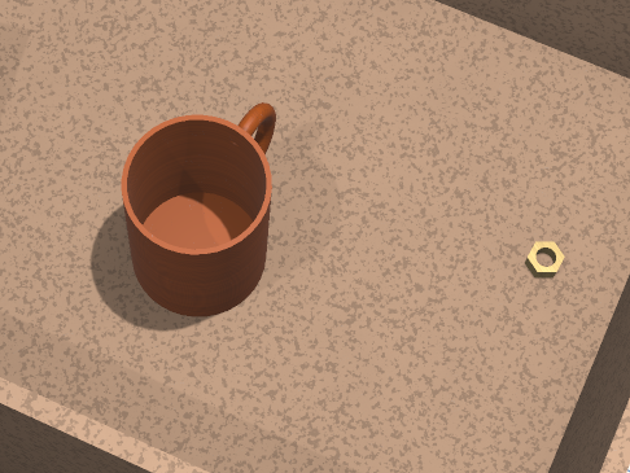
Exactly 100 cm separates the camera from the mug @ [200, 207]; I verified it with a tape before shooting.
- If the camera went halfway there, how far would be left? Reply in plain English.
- It works out to 50 cm.
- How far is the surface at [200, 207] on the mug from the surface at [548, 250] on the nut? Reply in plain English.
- Taking depth into account, the surface at [200, 207] on the mug and the surface at [548, 250] on the nut are 21.3 cm apart.
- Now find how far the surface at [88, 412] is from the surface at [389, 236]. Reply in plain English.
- The Euclidean distance from the surface at [389, 236] to the surface at [88, 412] measures 21.3 cm.
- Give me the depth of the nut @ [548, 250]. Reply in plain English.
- Seen from the camera, the nut @ [548, 250] lies at a depth of 100 cm.
